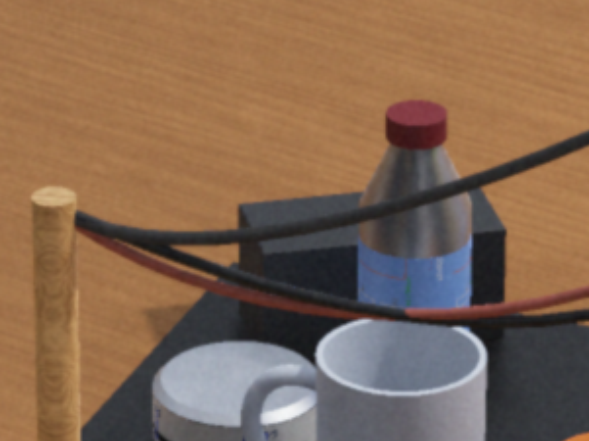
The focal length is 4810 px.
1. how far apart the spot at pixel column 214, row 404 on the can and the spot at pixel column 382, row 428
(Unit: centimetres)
about 12 cm
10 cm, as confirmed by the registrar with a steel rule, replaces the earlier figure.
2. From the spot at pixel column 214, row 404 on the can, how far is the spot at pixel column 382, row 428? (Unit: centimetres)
10 cm
